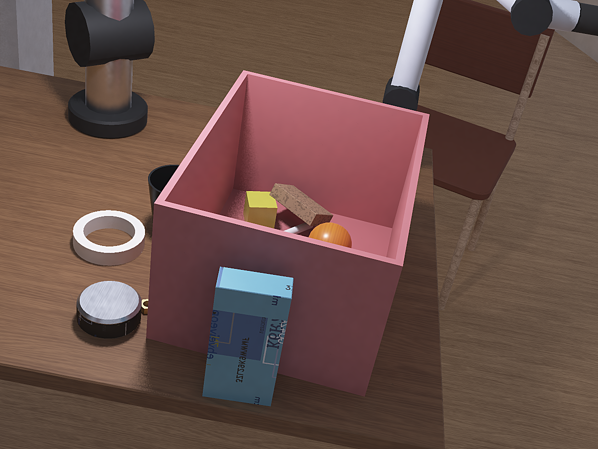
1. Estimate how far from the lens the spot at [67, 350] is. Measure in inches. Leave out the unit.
41
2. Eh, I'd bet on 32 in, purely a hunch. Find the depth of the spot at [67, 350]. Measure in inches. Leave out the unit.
41
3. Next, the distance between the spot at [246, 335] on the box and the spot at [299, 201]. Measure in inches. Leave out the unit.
14.9
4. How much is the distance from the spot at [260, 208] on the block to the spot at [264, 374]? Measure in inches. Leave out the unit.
14.3
